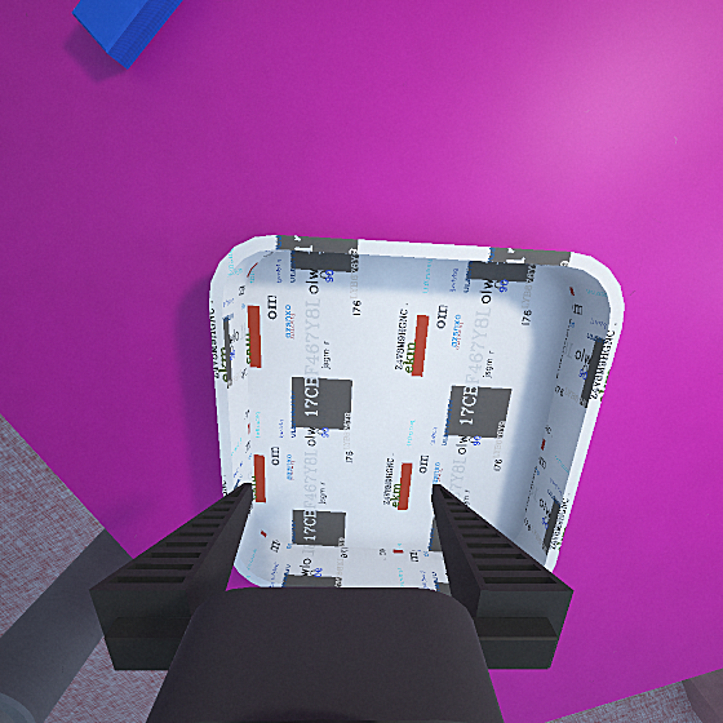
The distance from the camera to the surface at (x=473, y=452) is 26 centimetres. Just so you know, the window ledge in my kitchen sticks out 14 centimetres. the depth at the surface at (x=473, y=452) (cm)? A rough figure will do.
26 centimetres, as you mentioned.
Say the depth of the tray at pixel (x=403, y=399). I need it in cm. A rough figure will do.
The camera is 25 centimetres from the tray at pixel (x=403, y=399).
